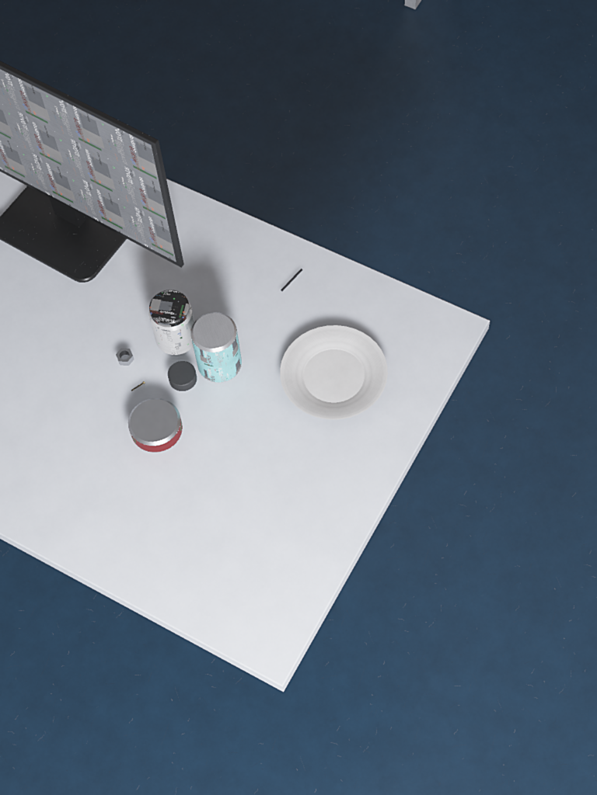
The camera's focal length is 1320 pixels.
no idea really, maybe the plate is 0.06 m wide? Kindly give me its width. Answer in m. 0.18
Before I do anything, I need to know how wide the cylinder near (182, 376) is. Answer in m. 0.04
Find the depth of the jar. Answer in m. 2.13
